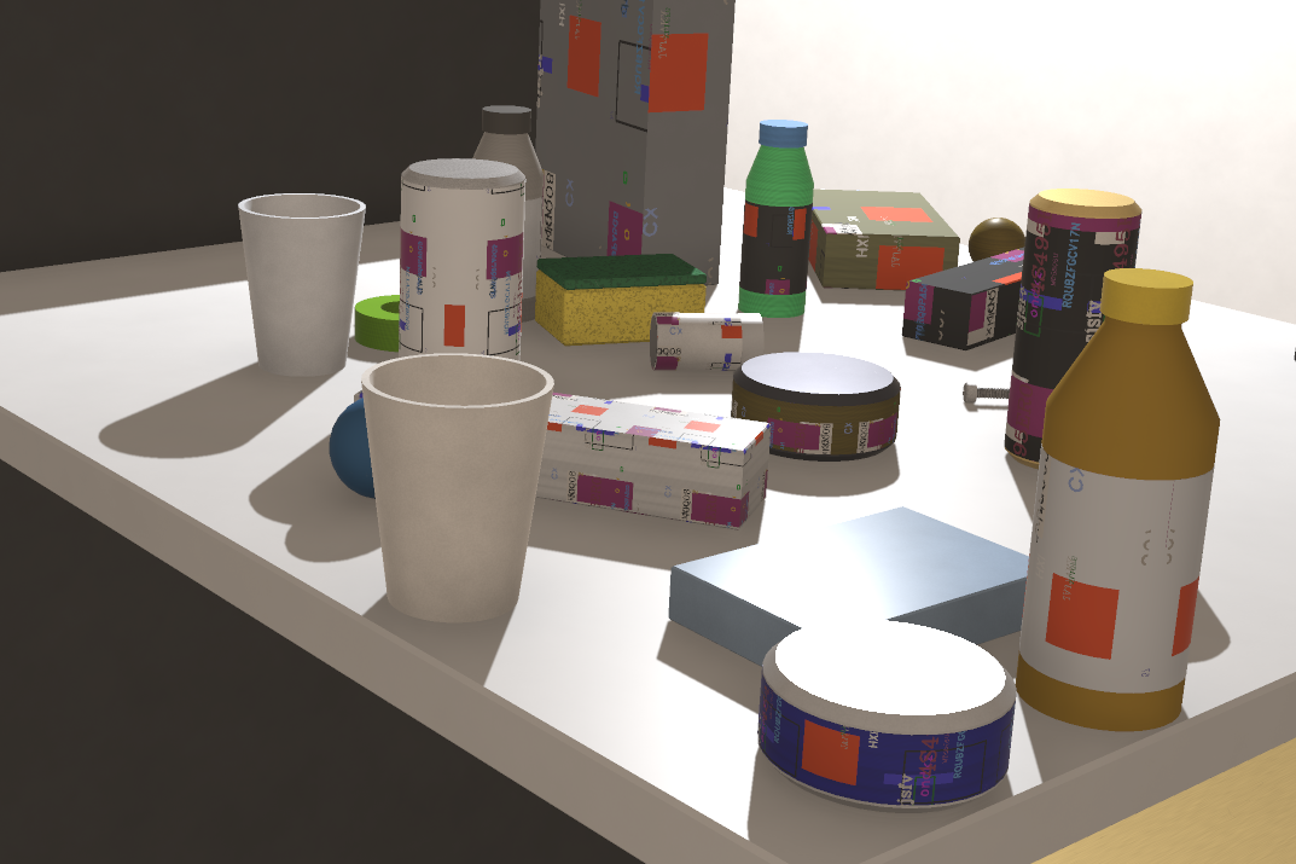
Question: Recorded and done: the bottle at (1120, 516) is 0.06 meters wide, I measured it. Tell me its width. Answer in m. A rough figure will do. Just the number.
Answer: 0.06

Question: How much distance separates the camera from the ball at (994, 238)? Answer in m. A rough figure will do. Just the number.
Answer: 1.42

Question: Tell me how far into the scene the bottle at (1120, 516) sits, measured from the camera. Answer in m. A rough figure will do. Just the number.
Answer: 0.71

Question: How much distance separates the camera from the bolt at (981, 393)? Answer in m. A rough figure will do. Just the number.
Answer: 1.13

